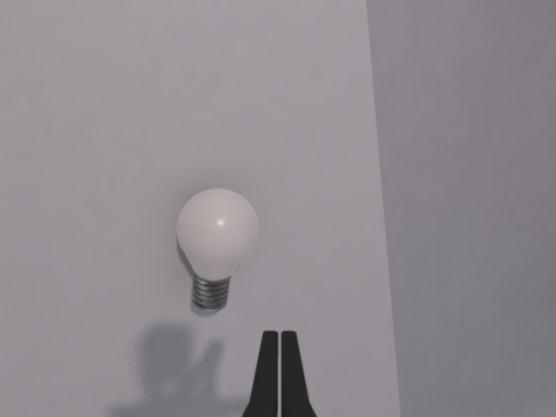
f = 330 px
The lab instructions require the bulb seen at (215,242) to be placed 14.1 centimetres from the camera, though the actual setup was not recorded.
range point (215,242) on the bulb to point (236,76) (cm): 11.3
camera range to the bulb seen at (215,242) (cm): 19.6
